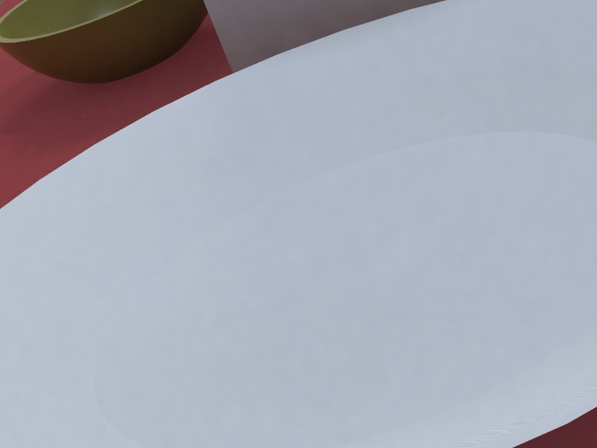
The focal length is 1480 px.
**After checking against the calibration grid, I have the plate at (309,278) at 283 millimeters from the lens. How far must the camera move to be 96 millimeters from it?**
187 millimeters

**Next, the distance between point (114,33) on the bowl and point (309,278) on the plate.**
177 millimeters

